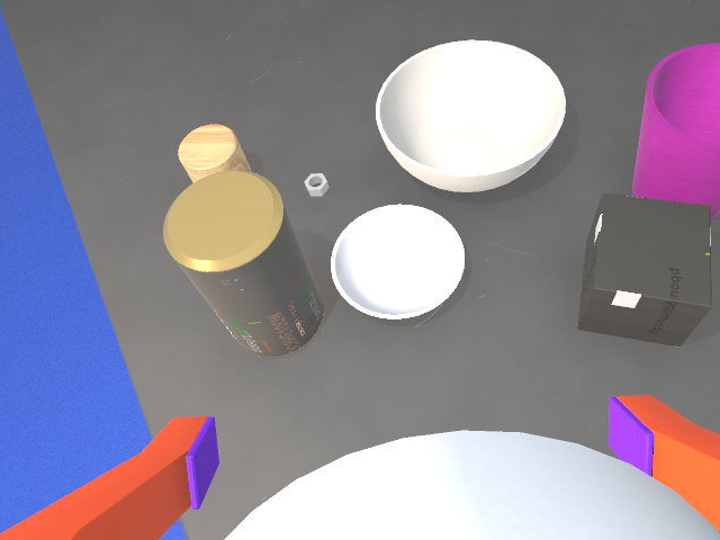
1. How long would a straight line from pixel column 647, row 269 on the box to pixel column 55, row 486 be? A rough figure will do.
48 inches.
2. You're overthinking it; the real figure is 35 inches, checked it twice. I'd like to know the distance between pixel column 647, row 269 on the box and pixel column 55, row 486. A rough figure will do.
35 inches.
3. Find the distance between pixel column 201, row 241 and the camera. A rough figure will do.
9 inches.
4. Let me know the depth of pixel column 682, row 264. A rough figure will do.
10 inches.
